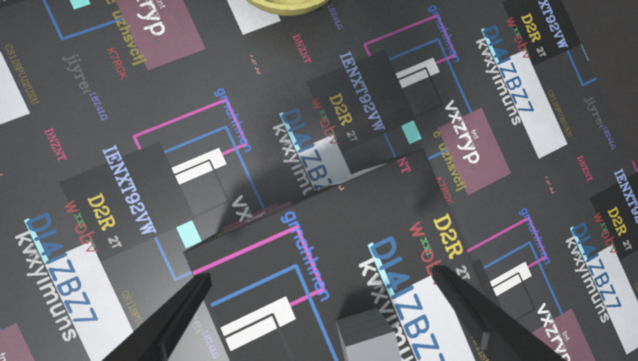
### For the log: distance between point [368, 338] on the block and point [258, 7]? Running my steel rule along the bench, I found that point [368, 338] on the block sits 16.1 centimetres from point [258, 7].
Straight line: 16.1 centimetres.

